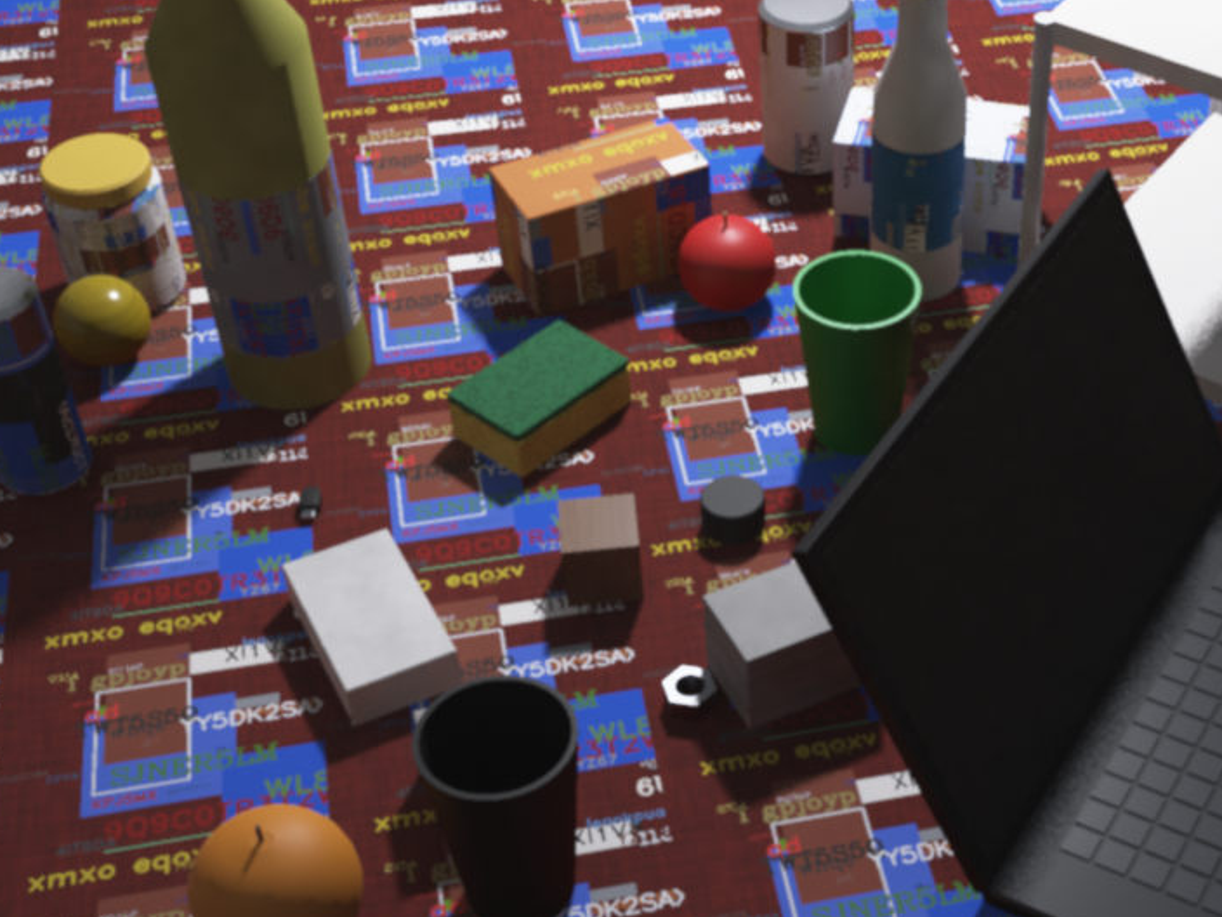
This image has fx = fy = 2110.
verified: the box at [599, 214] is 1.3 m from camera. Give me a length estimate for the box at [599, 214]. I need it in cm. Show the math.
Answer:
Distance from the camera ≈ 130.0 cm, as given
Opposite edges: (498, 247), (710, 185)
Span in the image = √((710 − 498)² + (247 − 185)²) = 221 px
Physical span = distance from the camera × span in the image ÷ focal length = 130.0 × 221 ÷ 2110 = 13.6 cm
